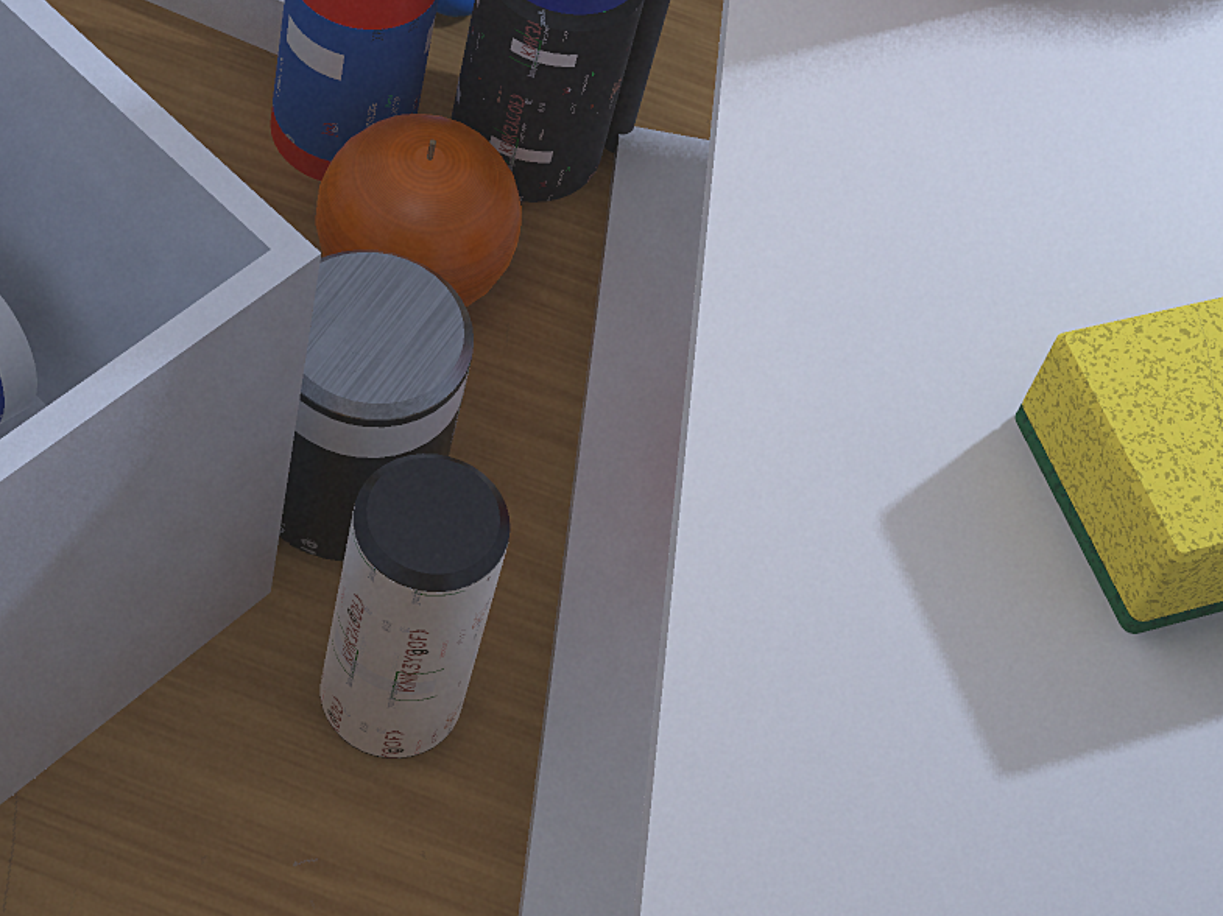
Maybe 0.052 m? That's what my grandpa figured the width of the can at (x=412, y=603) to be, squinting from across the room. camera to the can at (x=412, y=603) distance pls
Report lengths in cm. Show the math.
Real span ≈ 5.1 cm
Edges: (338, 591), (485, 621)
Apparent span = √((485 − 338)² + (621 − 591)²) = 150 px
Focal length ≈ 2770 px
Depth = focal length × real span ÷ apparent span = 2770 × 5.1 ÷ 150 = 94.2 cm
